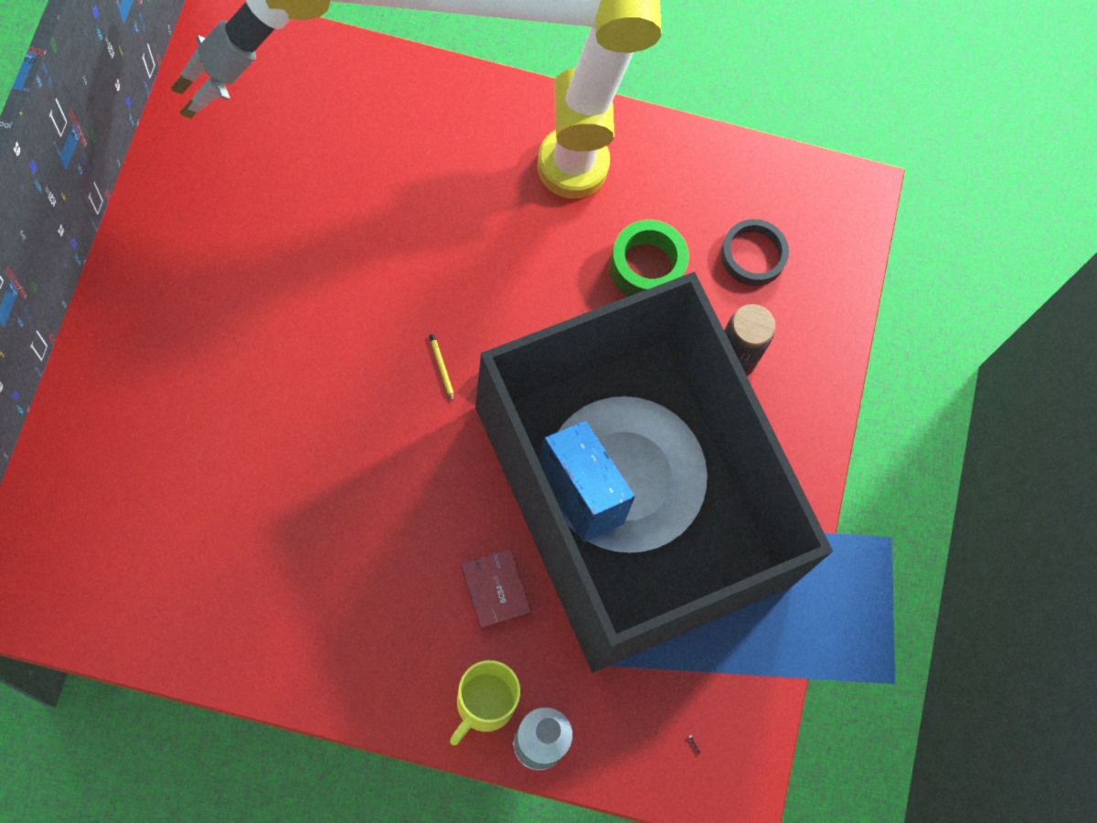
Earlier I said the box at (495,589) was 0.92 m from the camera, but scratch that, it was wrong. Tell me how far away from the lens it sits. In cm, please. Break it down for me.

Physical size ≈ 7.0 cm
Edges: (470, 597), (520, 581)
Apparent size = √((520 - 470)² + (597 - 581)²) = 52 px
Focal length ≈ 1510 px
Depth = focal length · physical size / apparent size = 1510 · 7.0 / 52 = 203.3 cm
